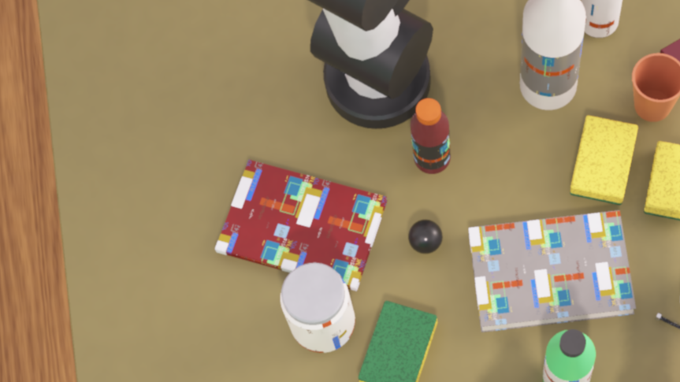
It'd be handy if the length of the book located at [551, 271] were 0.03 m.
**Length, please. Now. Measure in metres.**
0.19 m.

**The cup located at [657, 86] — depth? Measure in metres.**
1.98 m.

